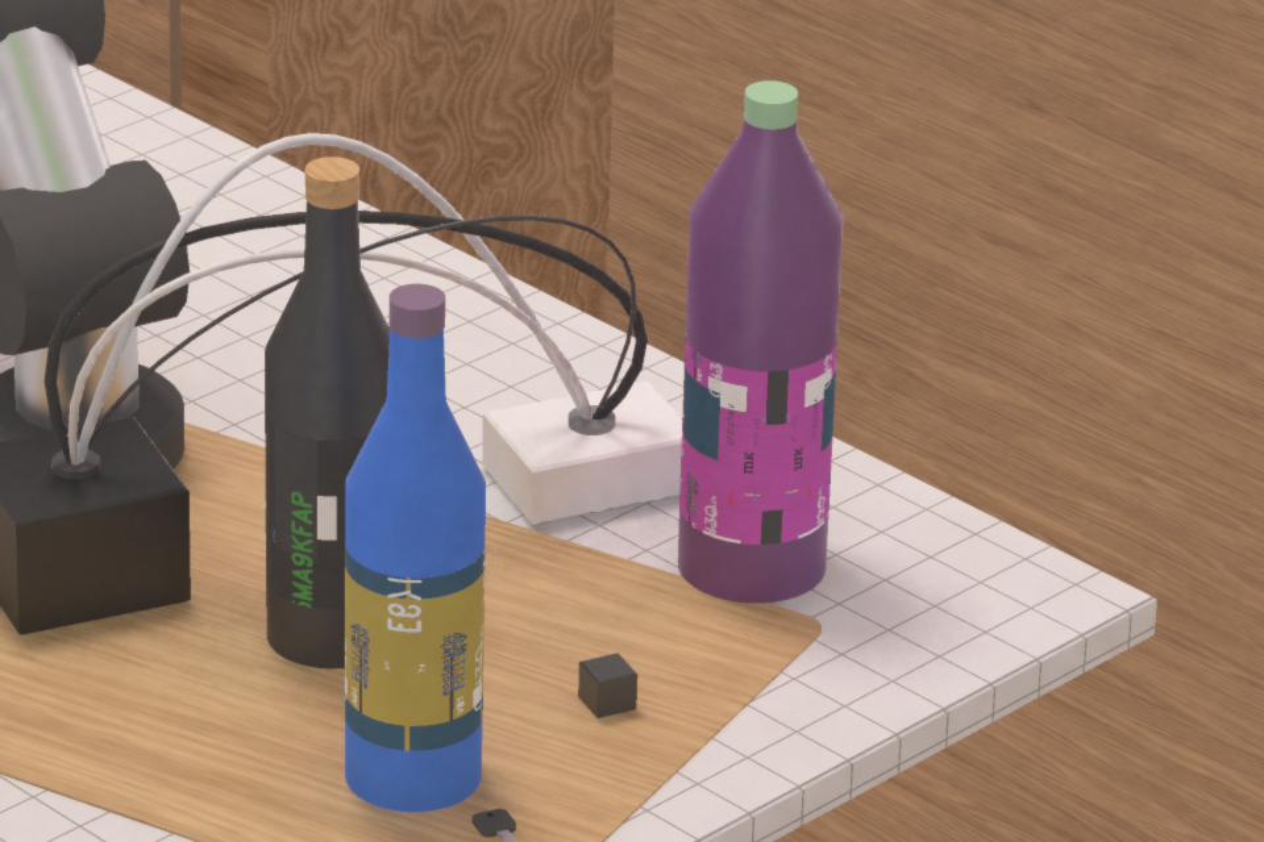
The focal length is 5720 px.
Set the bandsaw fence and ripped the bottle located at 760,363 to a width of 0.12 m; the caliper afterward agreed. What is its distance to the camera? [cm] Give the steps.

Real span = 12.0 cm (as stated)
Edge pixels: (685, 339), (836, 344)
Span in pixels = √((836 − 685)² + (344 − 339)²) = 151 px
Distance = focal length × real span / span in pixels = 5720 × 12.0 / 151 = 454.6 cm
